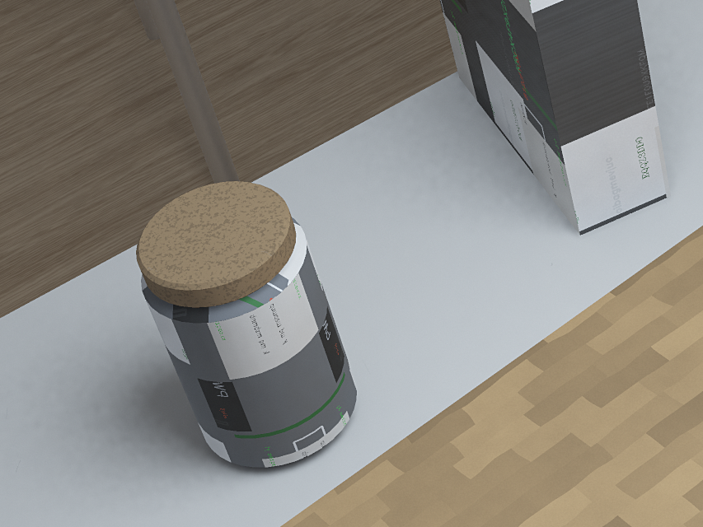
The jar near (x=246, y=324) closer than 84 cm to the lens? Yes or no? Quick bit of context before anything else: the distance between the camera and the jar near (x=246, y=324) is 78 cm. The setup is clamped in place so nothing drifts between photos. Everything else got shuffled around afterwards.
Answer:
yes
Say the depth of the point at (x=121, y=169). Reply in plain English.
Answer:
Measured from the camera, the point at (x=121, y=169) is 200.2 cm away.
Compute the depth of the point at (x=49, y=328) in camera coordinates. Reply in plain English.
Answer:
The distance between the lens and the point at (x=49, y=328) is 94.8 cm.
